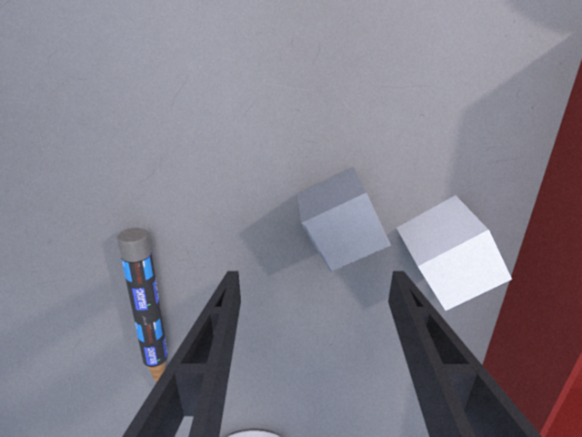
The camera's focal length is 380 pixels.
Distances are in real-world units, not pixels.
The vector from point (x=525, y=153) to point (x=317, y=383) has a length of 23.6 cm.
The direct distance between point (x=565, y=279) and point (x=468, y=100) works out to 11.9 cm.
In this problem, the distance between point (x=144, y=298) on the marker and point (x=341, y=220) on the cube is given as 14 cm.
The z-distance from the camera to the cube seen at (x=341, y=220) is 20 cm.
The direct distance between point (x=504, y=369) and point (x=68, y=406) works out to 36 cm.
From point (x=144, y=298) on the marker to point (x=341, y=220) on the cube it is 14 cm.
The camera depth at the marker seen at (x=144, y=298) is 24.5 cm.
